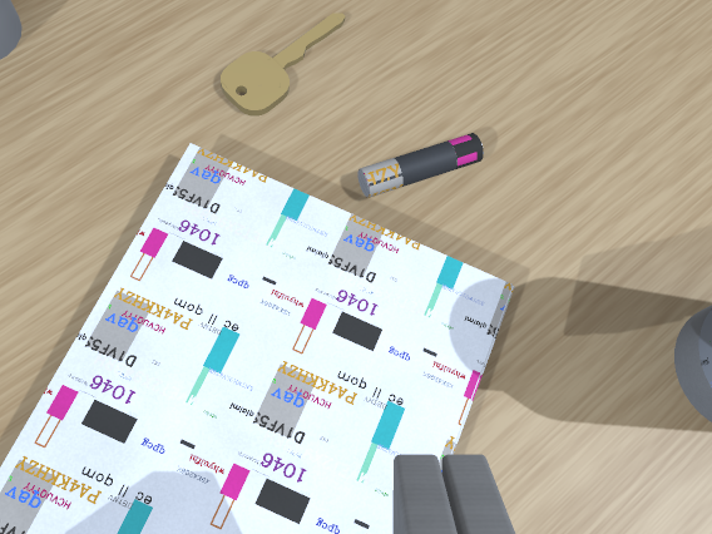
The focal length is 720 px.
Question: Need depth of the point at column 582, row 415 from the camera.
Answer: The distance between the lens and the point at column 582, row 415 is 0.235 m.

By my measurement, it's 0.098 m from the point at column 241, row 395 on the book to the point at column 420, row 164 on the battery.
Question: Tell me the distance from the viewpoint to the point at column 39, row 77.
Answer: Relative to the camera, the point at column 39, row 77 sits at a depth of 0.253 m.

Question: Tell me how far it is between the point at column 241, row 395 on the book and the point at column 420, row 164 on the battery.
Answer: The 3D distance between the point at column 241, row 395 on the book and the point at column 420, row 164 on the battery comes to 0.098 m.

